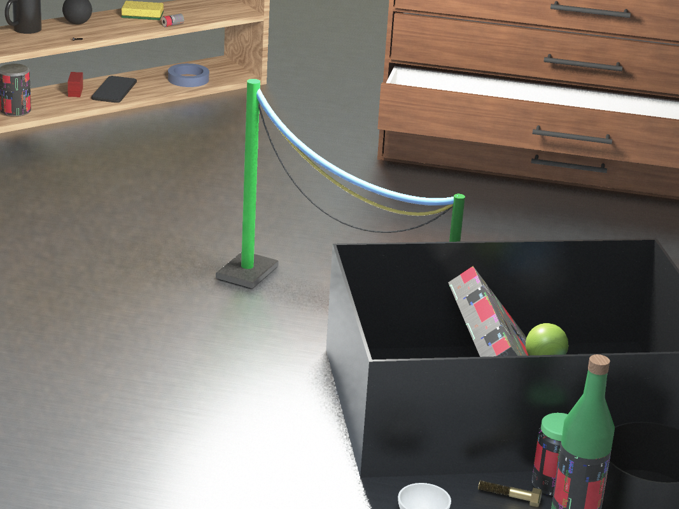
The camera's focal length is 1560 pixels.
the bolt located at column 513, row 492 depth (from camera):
8.1 ft
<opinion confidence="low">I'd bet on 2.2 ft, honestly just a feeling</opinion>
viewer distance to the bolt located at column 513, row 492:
8.1 ft
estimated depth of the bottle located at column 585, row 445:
7.6 ft
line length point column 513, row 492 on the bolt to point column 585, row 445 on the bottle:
0.7 ft
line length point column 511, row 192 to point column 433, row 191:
0.6 ft
